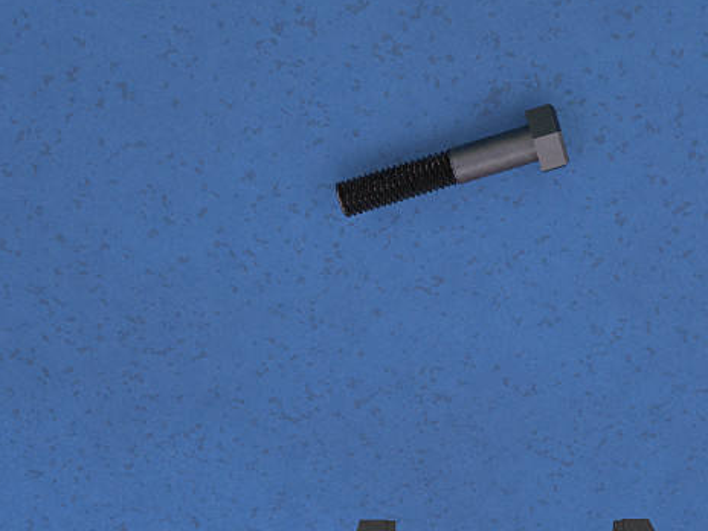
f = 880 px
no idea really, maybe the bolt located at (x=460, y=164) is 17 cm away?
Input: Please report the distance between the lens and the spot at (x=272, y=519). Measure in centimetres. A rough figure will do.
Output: Somewhere near 31 cm.
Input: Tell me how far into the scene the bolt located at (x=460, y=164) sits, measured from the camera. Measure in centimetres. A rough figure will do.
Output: Estimated at 22 cm.
